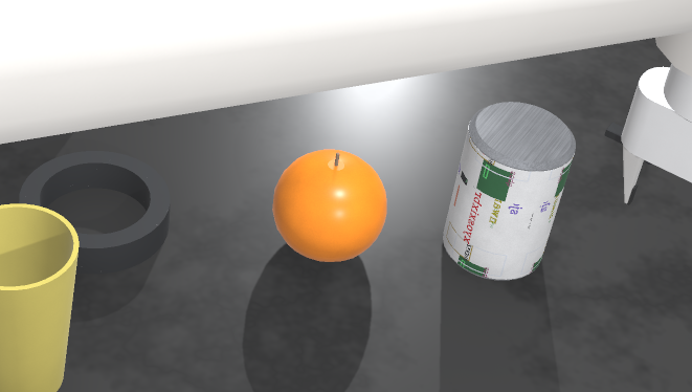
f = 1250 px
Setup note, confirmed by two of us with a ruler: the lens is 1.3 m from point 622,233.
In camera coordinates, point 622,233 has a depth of 1.3 m.
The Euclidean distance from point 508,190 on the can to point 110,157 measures 0.39 m.
